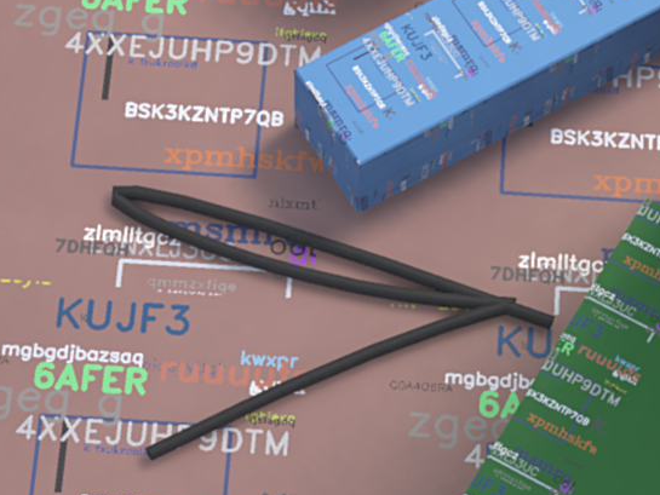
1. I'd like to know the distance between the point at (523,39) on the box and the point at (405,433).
150 mm
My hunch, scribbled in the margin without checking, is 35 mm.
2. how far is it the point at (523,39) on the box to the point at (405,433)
150 mm
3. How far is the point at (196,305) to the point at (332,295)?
49 mm
